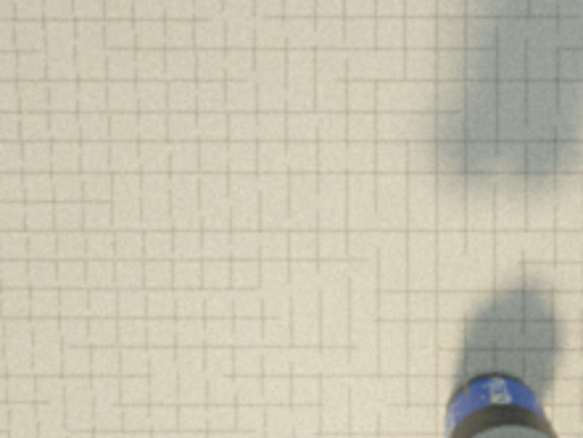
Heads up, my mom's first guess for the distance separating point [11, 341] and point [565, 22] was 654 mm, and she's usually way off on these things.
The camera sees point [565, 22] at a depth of 335 mm.
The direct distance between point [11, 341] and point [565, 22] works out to 411 mm.
